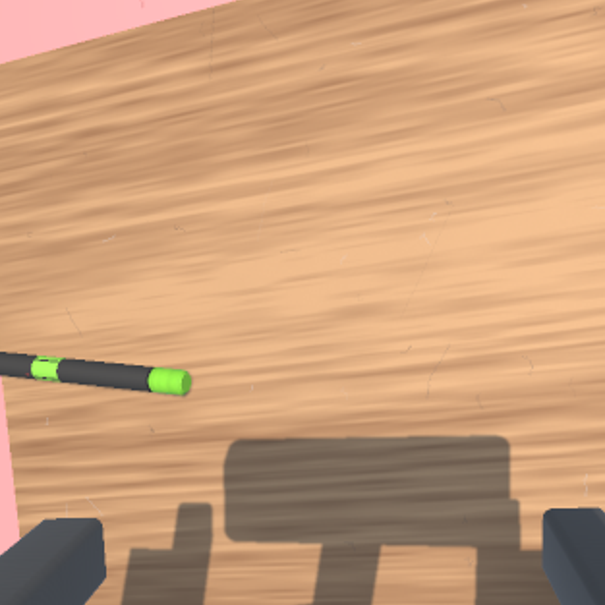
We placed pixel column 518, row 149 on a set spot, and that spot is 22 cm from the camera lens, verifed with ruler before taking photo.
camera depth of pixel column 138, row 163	27 cm
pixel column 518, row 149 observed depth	22 cm
